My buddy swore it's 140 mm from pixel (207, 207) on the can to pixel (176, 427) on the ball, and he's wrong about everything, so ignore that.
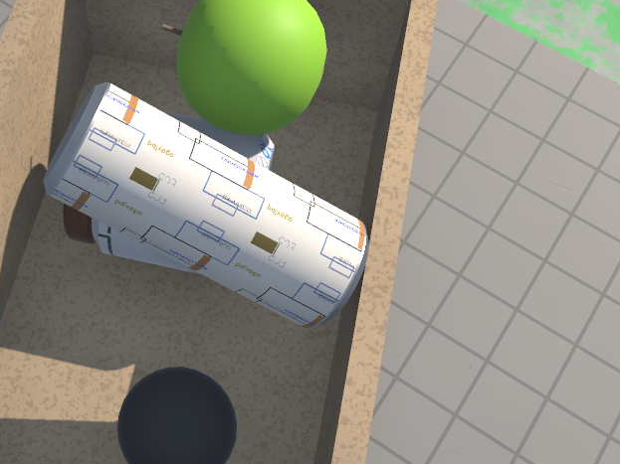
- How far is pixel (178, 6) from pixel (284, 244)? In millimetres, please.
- 195 mm.
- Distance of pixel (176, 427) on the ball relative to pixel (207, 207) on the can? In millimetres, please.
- 114 mm.
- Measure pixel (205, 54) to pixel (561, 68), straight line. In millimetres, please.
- 266 mm.
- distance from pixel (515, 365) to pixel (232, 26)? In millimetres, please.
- 235 mm.
